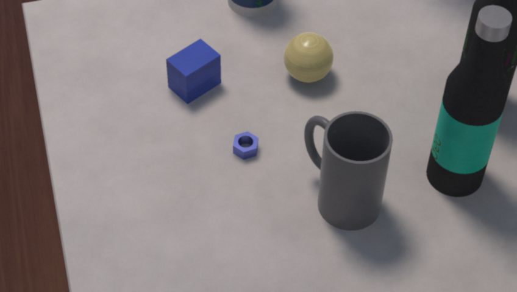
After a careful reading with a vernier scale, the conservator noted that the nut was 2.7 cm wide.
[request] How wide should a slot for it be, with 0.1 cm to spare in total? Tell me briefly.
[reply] Going by the figure you gave, it's 2.8 cm.
